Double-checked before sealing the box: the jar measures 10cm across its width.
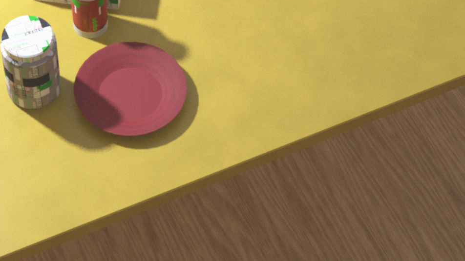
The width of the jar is 10cm.
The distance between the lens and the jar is 260cm.
